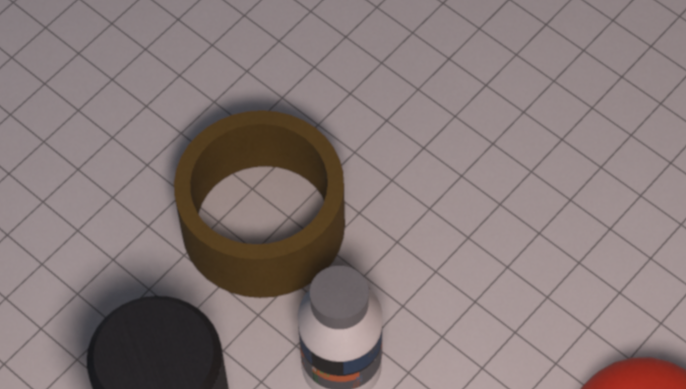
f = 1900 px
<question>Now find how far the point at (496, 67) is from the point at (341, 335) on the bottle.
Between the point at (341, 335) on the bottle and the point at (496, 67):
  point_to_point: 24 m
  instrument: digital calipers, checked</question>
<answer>About 24 cm, going by the photo. Is 24 m a typo?</answer>
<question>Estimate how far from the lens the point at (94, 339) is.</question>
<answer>Estimated at 91.9 cm.</answer>
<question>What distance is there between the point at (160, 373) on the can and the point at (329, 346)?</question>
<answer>Roughly 10.5 cm.</answer>
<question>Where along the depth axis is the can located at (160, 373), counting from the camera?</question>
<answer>It's roughly 90.8 cm from the lens.</answer>
